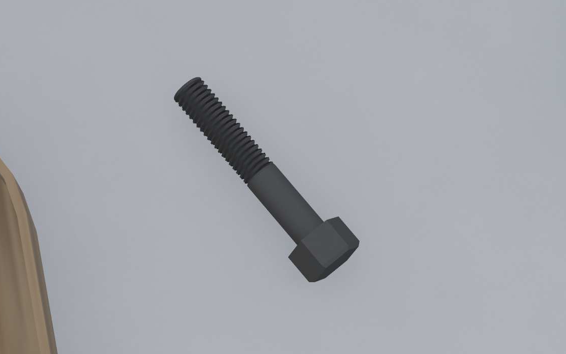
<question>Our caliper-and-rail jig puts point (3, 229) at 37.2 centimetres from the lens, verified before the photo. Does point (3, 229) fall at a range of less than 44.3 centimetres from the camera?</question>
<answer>yep</answer>
